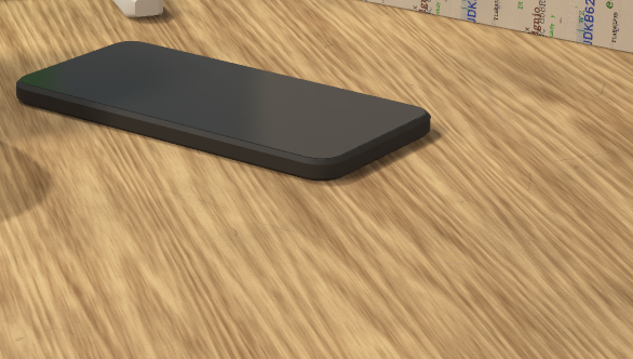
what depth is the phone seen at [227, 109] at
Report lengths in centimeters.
75.4
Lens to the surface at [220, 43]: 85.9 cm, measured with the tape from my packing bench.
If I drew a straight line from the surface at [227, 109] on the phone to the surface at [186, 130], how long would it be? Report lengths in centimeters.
2.4
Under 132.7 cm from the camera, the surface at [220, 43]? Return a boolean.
true
